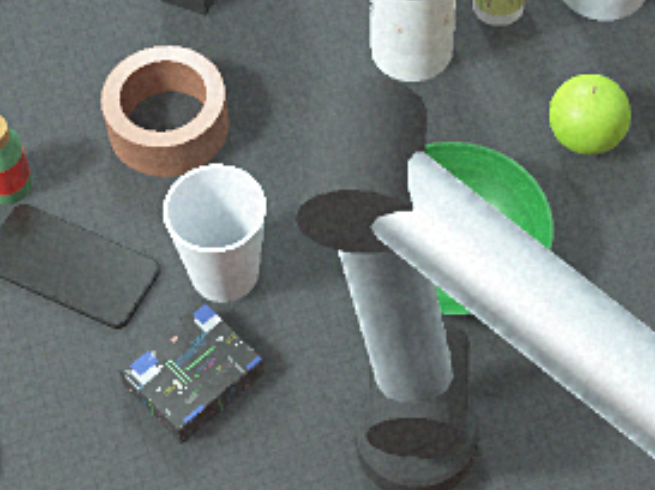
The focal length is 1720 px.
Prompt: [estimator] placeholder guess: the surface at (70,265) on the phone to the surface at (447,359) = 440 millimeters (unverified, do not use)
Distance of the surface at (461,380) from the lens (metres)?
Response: 1.28 meters

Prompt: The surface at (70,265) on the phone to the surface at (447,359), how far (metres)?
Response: 0.38 meters

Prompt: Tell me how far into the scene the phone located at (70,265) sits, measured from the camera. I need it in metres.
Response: 1.47 meters

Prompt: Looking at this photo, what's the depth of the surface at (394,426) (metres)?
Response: 1.27 meters

